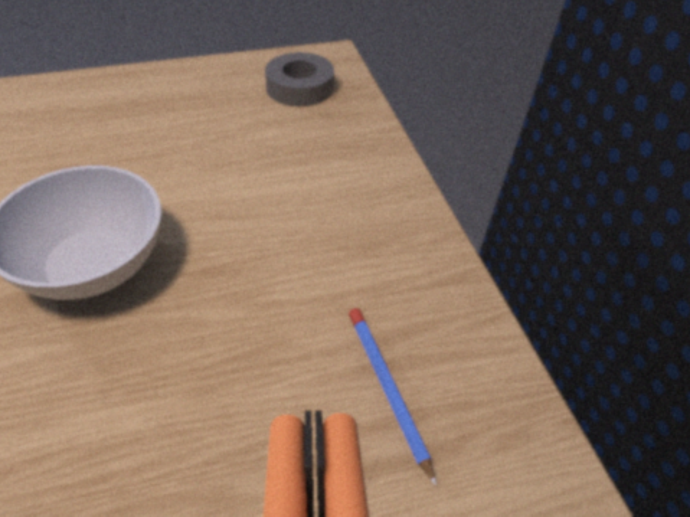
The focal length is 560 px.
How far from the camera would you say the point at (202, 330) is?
0.339 m.
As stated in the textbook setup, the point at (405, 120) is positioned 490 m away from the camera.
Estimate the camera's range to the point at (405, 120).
Roughly 1.901 m. The 490 m figure must have the wrong number or unit.
